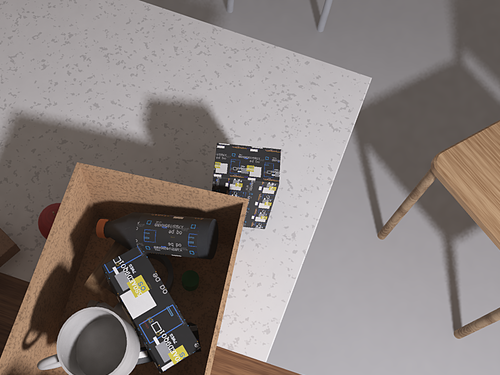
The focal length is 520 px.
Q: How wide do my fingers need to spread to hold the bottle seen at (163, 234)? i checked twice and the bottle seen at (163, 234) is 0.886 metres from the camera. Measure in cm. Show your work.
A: Depth: about 88.6 cm (as stated)
Edge pixels: (155, 253), (159, 214)
Size in pixels = sqrt((159 - 155)^2 + (253 - 214)^2) = 39 px
Real size = depth * size in pixels / focal length = 88.6 * 39 / 520 = 6.6 cm
